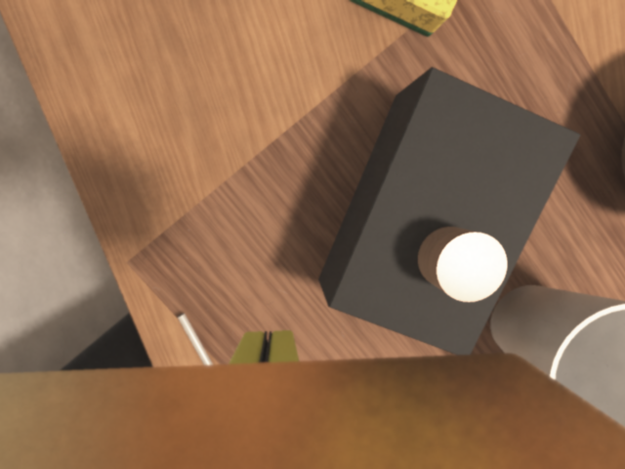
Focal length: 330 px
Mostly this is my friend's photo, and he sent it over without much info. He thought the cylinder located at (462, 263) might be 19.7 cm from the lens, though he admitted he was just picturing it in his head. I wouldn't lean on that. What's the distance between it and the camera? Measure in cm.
18.3 cm
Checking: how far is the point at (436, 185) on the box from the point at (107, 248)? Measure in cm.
24.3 cm
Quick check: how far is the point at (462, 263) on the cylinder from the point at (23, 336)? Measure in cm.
57.4 cm
